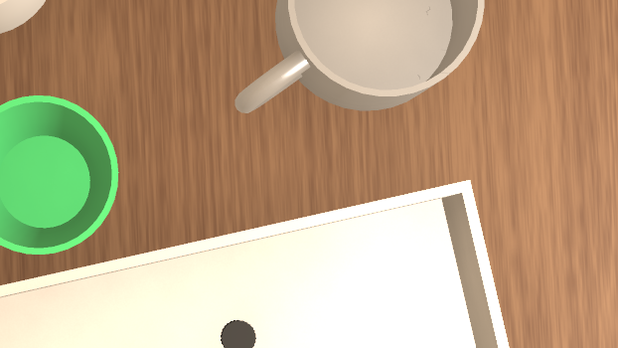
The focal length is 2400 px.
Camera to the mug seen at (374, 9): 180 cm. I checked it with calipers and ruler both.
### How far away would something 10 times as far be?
1800 cm

